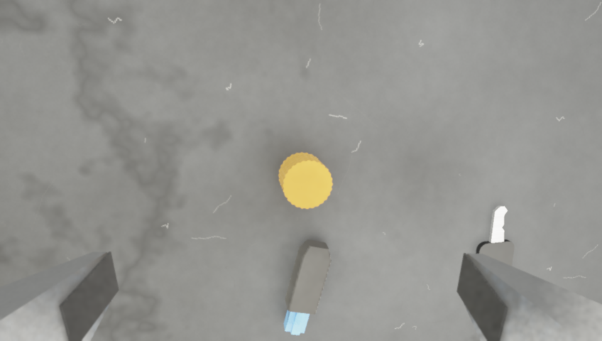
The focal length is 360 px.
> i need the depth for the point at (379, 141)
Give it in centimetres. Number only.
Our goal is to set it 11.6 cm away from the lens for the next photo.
20.1
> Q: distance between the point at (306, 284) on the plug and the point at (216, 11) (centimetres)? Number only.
14.9
